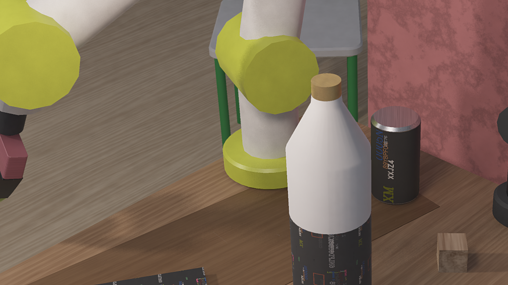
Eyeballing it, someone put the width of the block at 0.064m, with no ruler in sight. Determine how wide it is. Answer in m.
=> 0.037m.
